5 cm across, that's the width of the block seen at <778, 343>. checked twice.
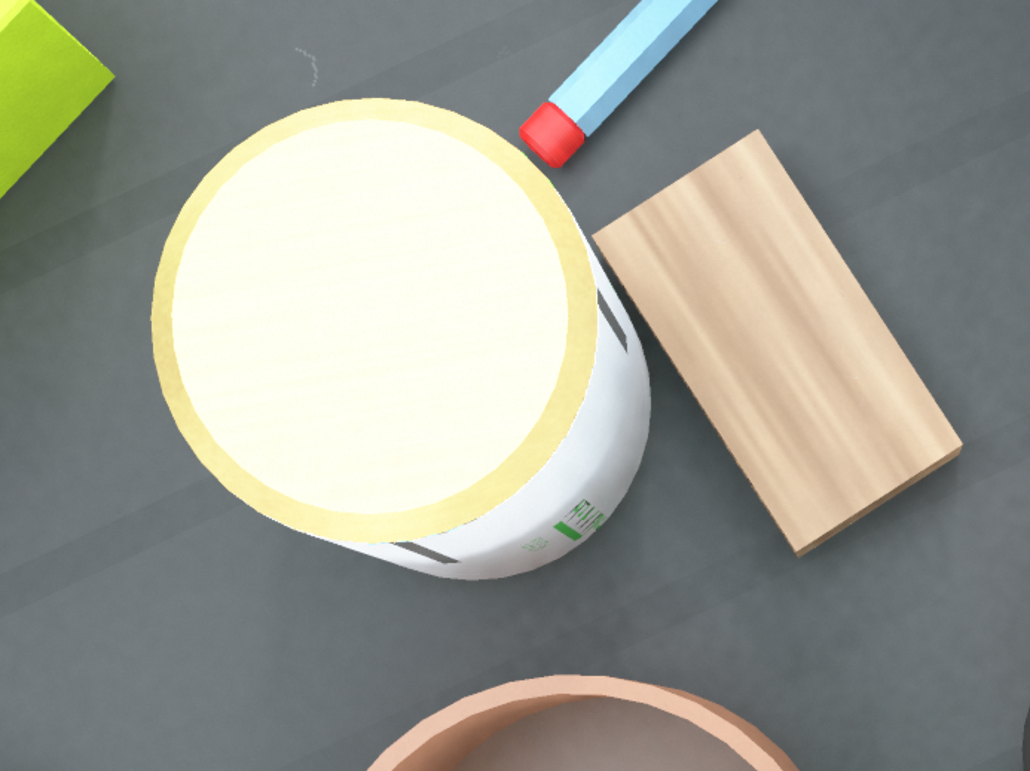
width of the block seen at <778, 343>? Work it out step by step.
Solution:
Physical size ≈ 5.0 cm (from the question)
No estimate is needed, so the answer is 5.0 cm.
